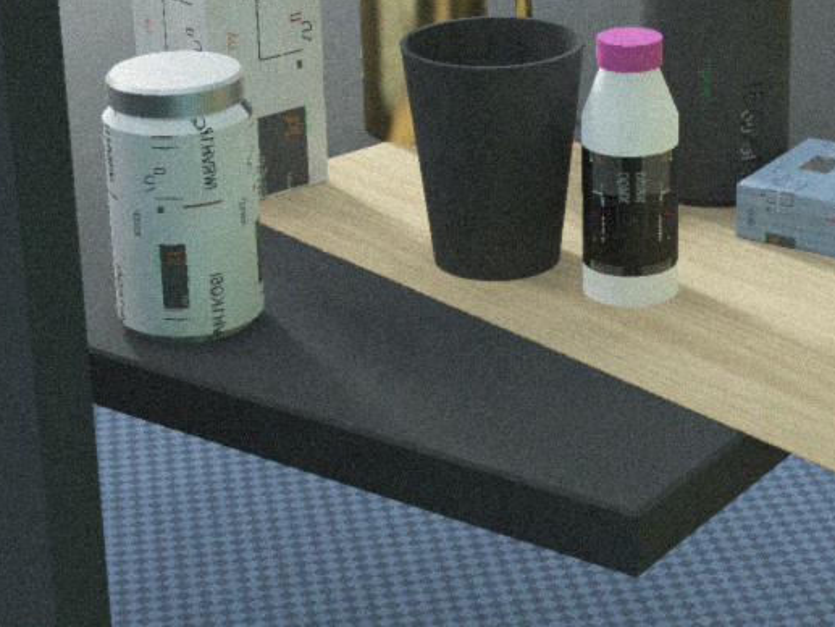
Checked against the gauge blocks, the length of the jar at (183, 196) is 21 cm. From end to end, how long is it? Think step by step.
Actual span ≈ 21.0 cm (from the question)
So the length is 21.0 cm.
